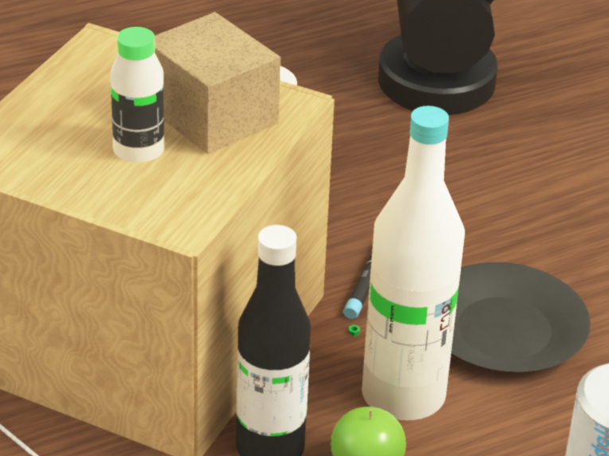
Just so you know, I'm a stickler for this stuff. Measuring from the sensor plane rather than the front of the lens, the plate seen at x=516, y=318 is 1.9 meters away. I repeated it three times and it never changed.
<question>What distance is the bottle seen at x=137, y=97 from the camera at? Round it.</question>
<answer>1.6 meters.</answer>
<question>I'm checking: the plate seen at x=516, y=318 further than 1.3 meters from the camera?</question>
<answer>Yep.</answer>
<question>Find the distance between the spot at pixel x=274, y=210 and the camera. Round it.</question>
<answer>1.7 meters.</answer>
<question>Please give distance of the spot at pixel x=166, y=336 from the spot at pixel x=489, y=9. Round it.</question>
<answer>0.7 meters.</answer>
